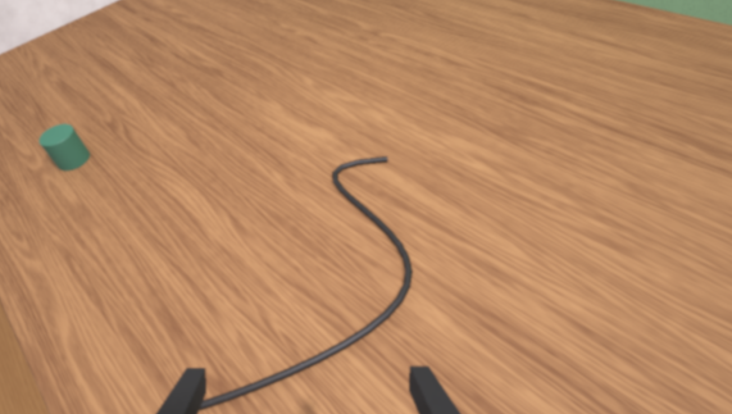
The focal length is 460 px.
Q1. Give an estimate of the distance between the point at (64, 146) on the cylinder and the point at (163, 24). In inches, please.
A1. 14.4 inches

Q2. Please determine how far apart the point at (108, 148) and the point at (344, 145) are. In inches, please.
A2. 11.9 inches

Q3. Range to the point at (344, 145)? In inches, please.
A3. 20.6 inches

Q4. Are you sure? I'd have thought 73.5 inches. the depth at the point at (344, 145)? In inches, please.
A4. 20.6 inches

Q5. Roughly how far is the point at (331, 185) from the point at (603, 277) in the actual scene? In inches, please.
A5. 10 inches

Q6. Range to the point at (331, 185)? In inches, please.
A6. 18.9 inches

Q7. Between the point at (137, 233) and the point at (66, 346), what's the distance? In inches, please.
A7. 5 inches

